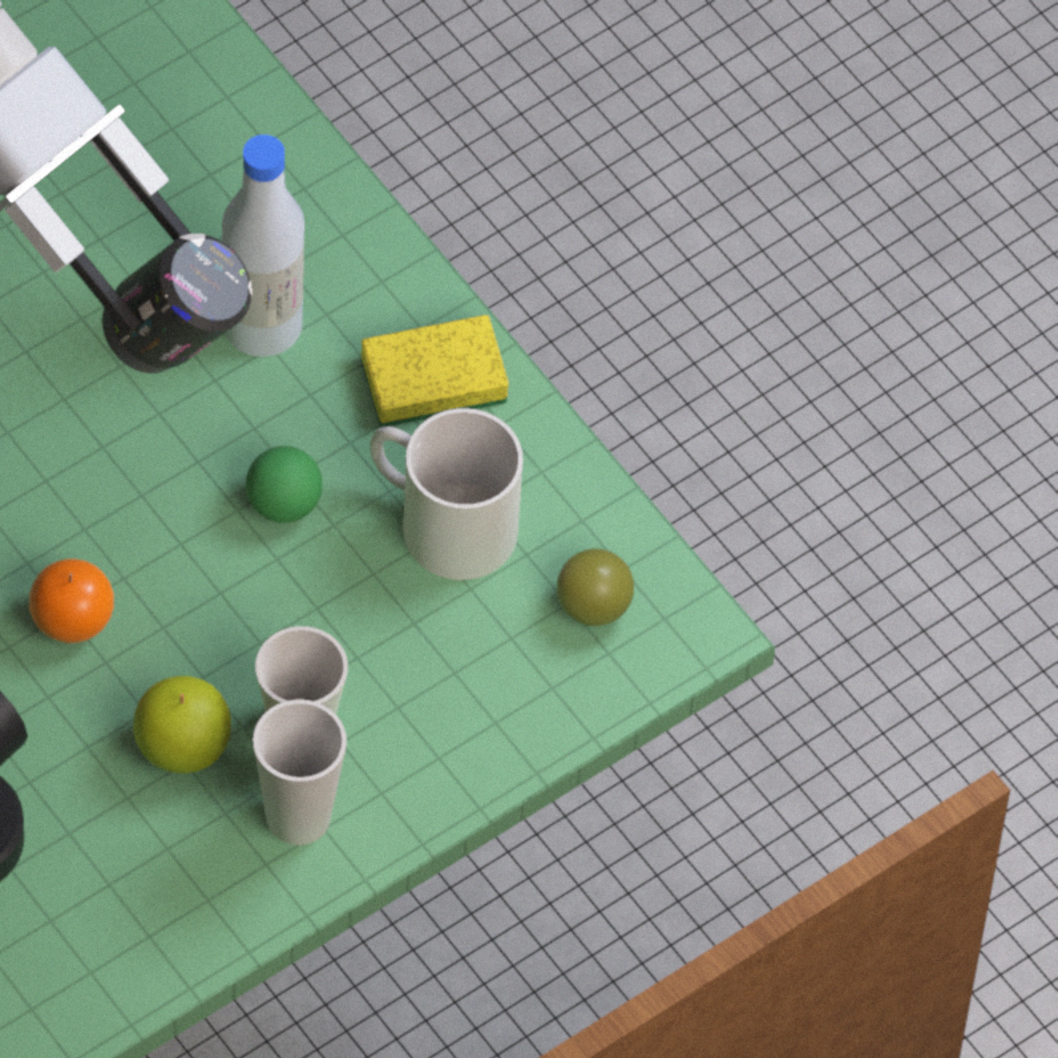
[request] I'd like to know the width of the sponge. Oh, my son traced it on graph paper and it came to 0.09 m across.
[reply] 0.09 m
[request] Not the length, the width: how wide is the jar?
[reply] 0.09 m
